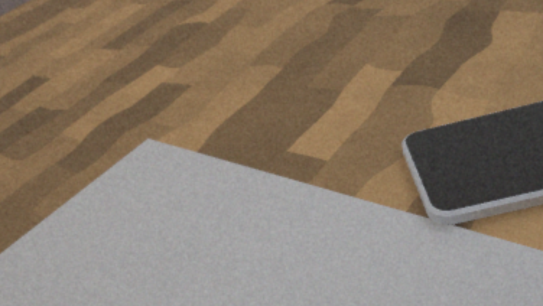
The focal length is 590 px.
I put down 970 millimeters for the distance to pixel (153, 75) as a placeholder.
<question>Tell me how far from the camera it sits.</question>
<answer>484 millimeters.</answer>
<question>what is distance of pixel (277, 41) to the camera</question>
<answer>476 millimeters.</answer>
